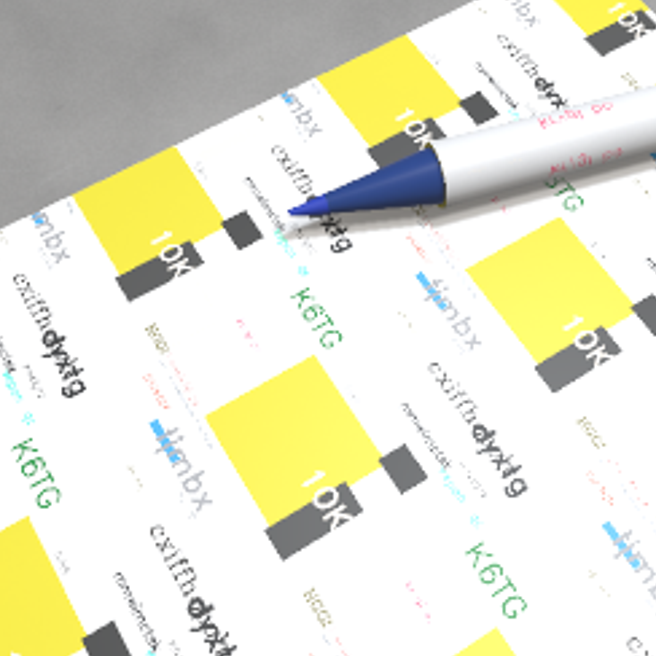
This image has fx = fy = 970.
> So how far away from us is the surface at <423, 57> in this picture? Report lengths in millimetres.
209 mm
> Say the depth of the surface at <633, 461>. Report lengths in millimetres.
170 mm
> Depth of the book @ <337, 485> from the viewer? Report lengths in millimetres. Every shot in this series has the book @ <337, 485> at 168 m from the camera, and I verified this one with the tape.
I think there's been a mix-up: it looks like 168 mm, not 168 m.
